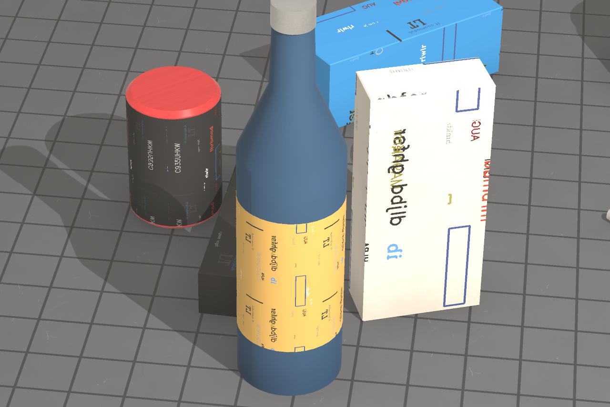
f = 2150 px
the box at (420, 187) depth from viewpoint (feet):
5
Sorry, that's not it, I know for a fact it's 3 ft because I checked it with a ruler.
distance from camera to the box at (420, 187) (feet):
3
